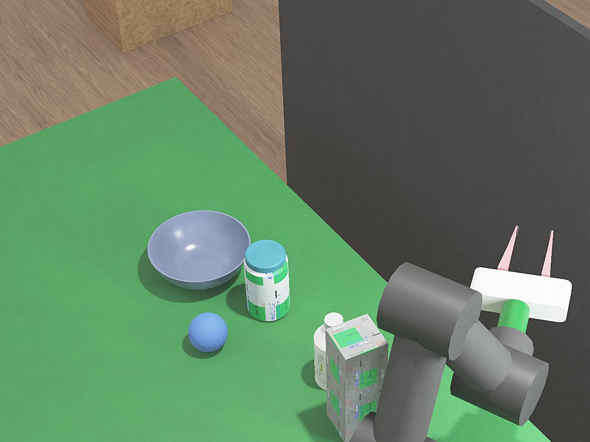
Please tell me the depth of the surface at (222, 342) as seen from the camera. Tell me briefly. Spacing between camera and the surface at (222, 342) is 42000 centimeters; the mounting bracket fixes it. It looks closer to 197 centimeters, so I'd double-check that 42000 centimeters.
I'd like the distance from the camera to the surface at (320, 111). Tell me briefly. Somewhere near 269 centimeters.
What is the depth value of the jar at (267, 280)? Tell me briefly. It's 196 centimeters away.
